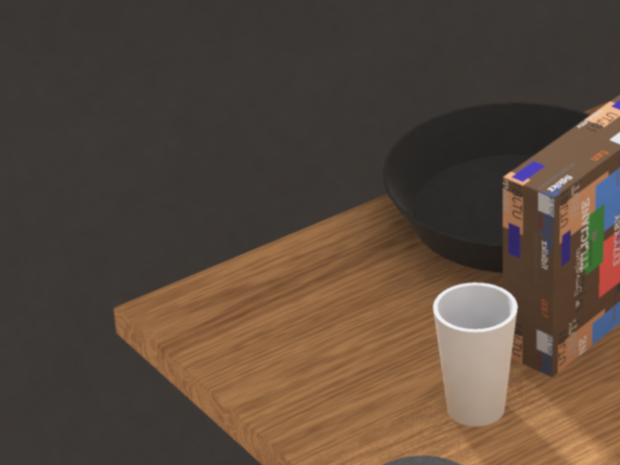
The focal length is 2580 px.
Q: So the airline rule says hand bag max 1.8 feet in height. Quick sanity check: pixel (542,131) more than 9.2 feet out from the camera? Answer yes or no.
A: No.
